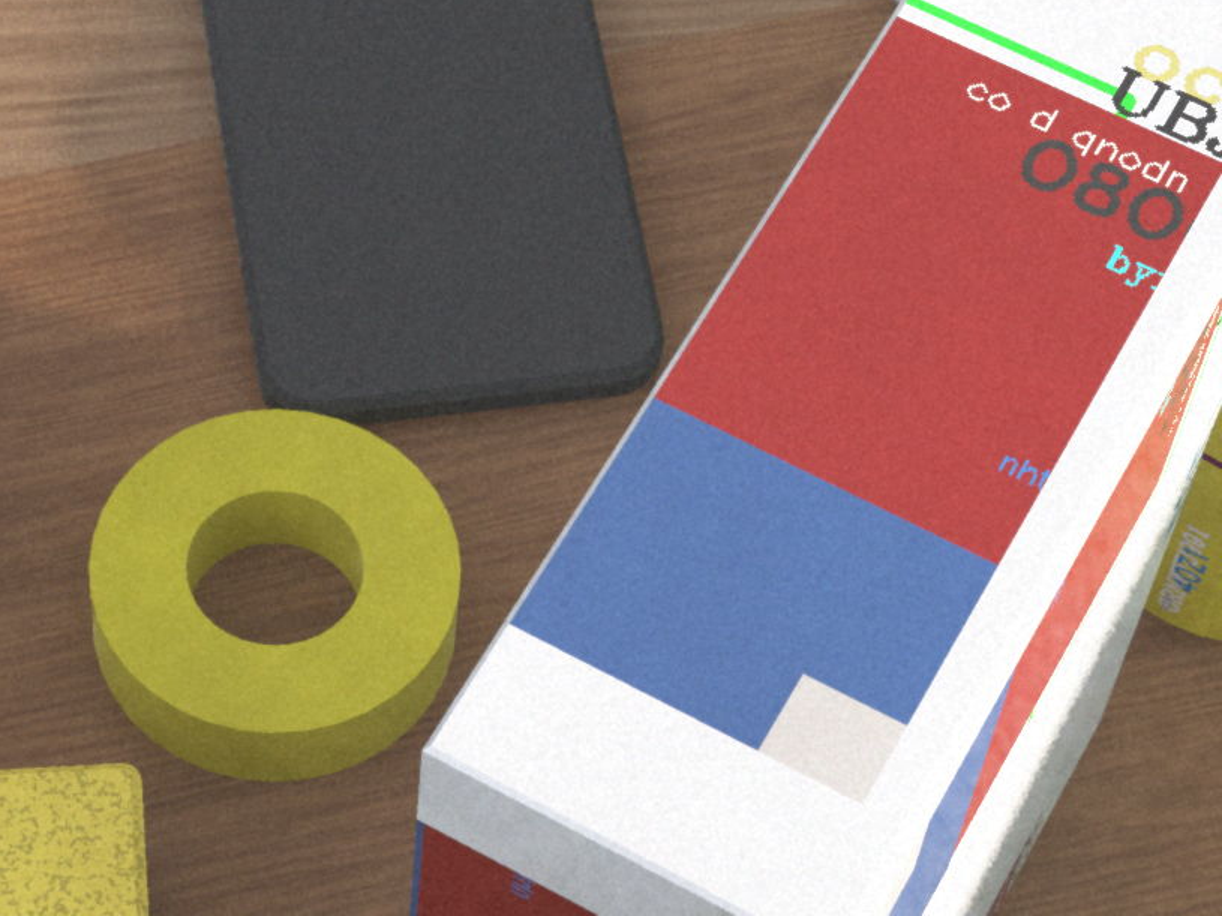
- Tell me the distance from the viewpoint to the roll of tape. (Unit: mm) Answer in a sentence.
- The scene depth at the roll of tape is 709 mm.
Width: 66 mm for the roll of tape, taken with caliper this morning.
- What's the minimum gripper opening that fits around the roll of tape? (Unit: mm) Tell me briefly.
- Measured across, the roll of tape comes to 66 mm.
